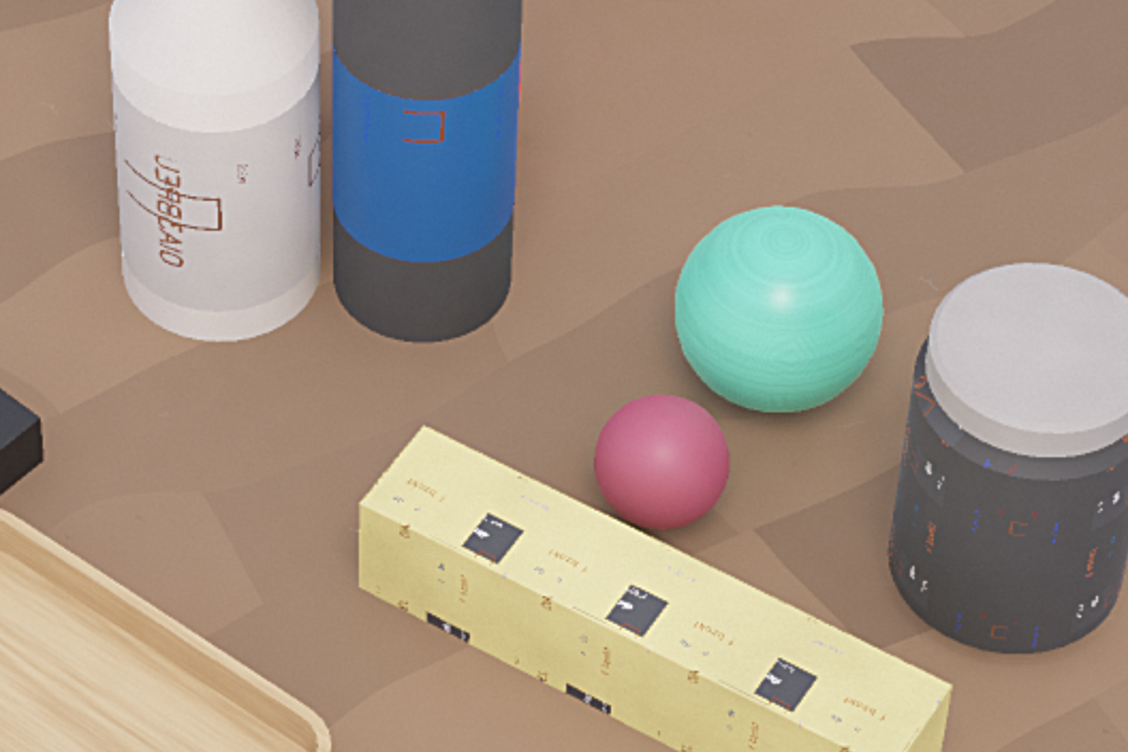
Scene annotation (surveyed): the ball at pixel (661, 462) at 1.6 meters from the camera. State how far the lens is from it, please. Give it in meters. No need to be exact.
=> 1.6 meters
